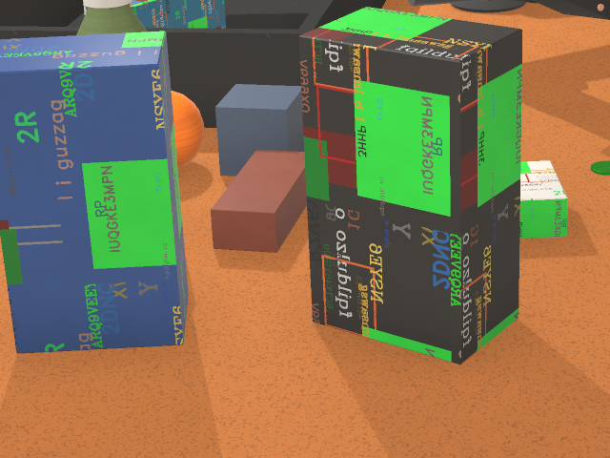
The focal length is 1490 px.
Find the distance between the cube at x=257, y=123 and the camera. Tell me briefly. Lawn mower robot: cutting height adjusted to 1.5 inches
Somewhere near 40.3 inches.
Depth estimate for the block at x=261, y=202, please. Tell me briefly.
36.5 inches from the camera.
